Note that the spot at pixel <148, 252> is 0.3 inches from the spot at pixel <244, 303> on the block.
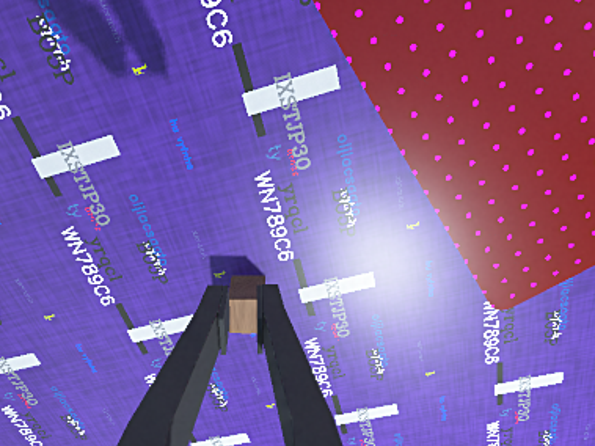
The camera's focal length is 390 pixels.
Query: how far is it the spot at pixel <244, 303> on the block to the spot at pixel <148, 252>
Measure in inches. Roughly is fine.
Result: That 0.3 inches doesn't fit this picture. I'd estimate 4 inches.
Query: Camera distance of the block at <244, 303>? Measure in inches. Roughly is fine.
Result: About 13 inches
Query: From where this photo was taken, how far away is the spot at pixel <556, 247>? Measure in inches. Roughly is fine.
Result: About 15 inches
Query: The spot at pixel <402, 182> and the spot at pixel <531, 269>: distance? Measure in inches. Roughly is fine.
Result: About 6 inches
